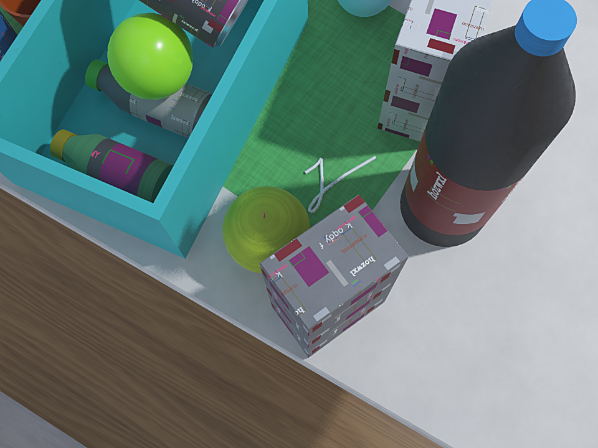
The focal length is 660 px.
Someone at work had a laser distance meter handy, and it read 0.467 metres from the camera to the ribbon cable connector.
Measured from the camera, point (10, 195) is 1.587 metres away.
